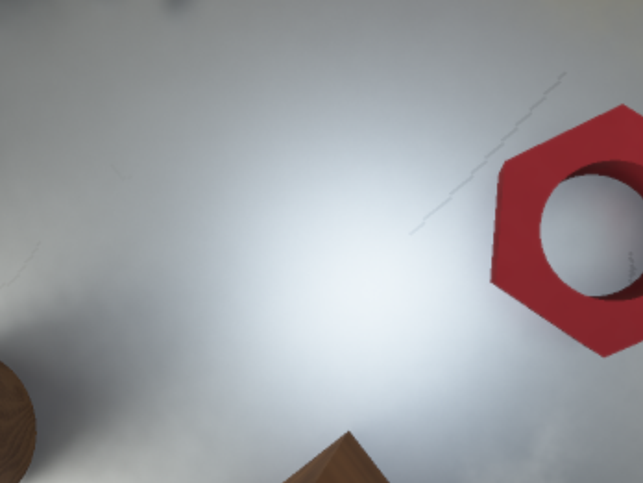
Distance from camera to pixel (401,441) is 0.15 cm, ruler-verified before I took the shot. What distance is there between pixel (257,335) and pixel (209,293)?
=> 0.014 m
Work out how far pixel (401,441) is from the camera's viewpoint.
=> 0.15 cm can't be right. It looks like about 0.15 m.
